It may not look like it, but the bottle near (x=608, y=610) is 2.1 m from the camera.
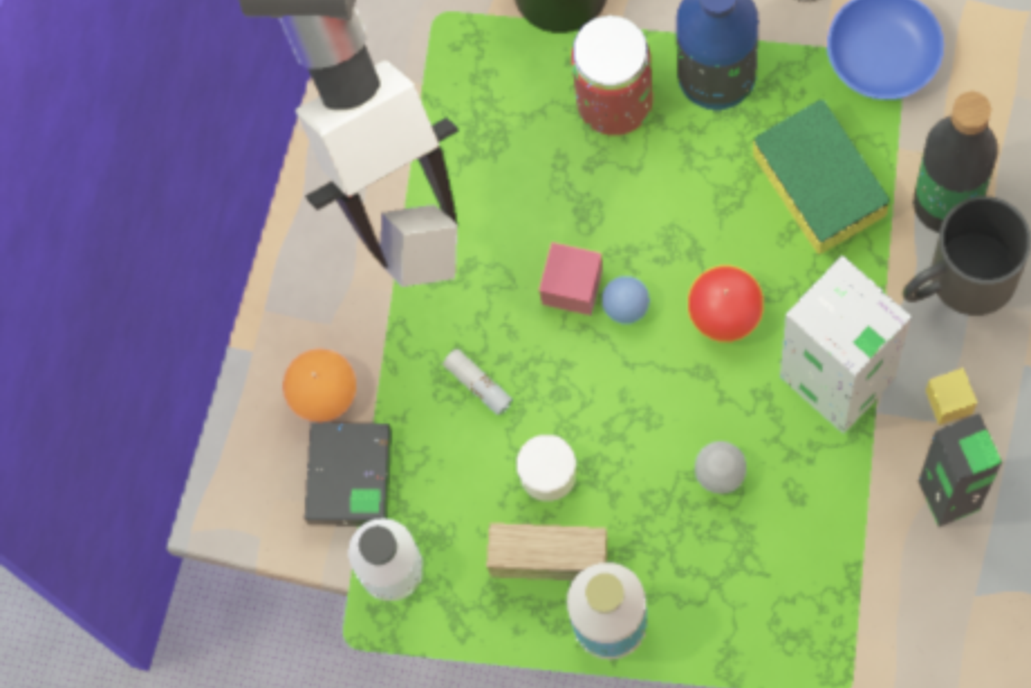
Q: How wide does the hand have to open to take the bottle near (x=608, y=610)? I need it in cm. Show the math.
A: Distance from the camera = 210.0 cm (given)
Opposite edges: (570, 610), (644, 610)
Span in pixels = 644 - 570 = 74 px
Focal length ~ 2750 px
Physical span = distance from the camera * span in pixels / focal length = 210.0 * 74 / 2750 = 5.7 cm
